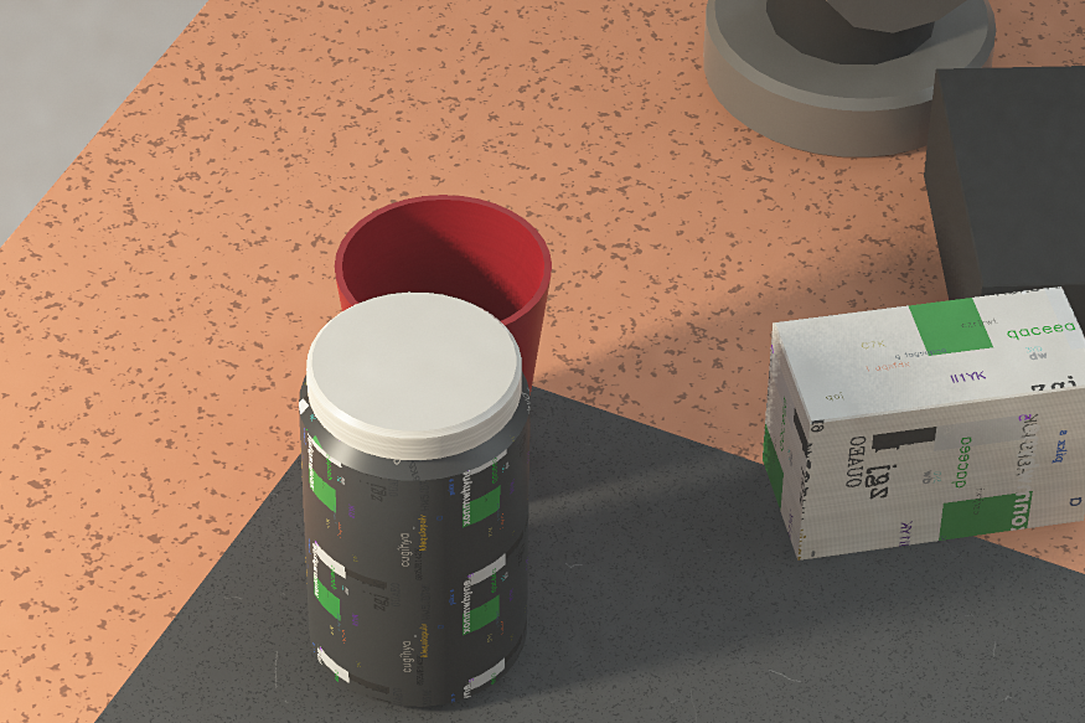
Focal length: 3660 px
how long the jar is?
16 cm
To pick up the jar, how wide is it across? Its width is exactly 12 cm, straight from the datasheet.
12 cm
